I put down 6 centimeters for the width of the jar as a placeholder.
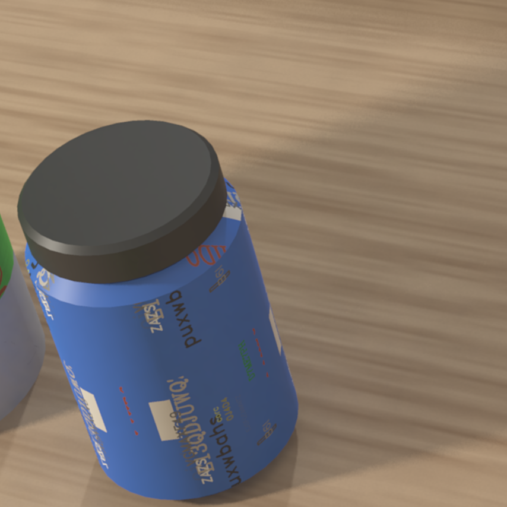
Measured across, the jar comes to 7 centimeters.
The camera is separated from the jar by 73 centimeters.
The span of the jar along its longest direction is 12 centimeters.
